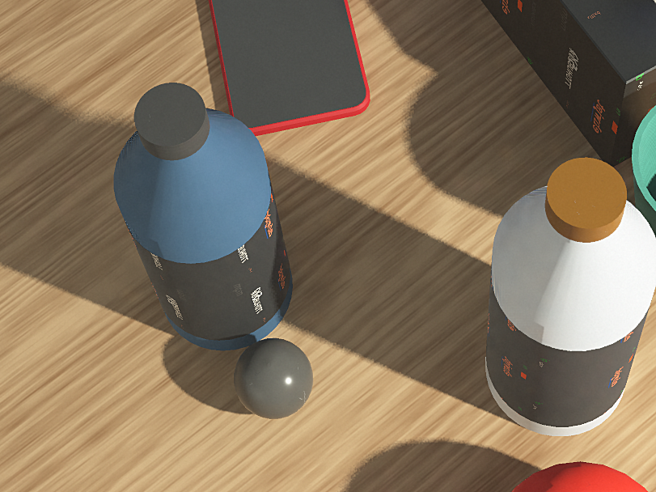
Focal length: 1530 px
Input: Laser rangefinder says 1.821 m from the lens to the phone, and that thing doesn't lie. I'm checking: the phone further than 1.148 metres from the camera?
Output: yes
